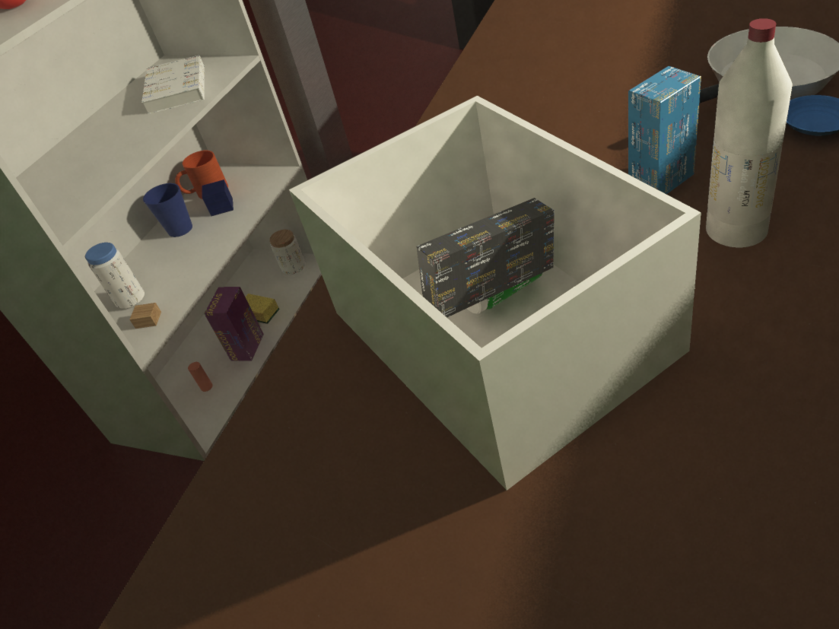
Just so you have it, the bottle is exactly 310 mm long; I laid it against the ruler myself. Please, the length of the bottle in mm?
310

